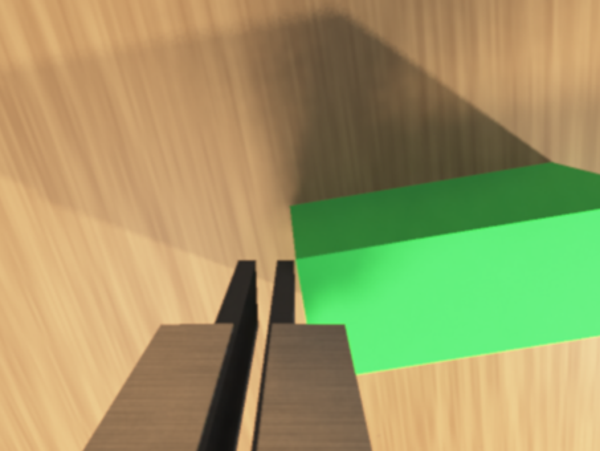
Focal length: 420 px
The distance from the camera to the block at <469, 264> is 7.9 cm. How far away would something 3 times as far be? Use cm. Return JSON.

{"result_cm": 23.7}

